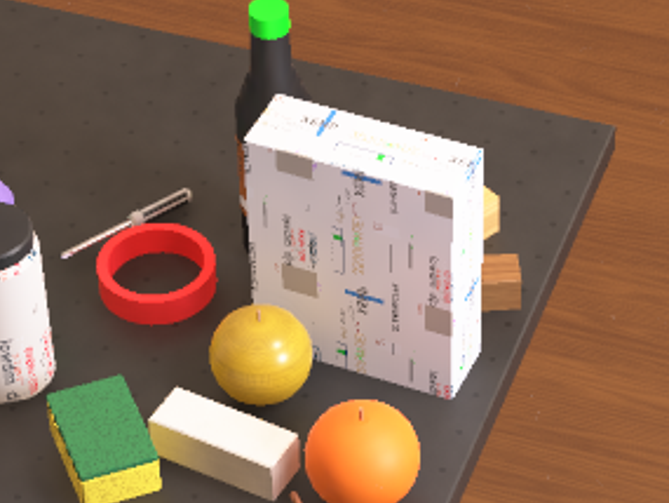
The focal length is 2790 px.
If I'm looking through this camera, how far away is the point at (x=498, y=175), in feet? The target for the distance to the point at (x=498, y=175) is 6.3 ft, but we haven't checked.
7.5

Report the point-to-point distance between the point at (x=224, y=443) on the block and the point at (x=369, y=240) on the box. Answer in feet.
0.6

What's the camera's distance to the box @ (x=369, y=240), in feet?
6.7

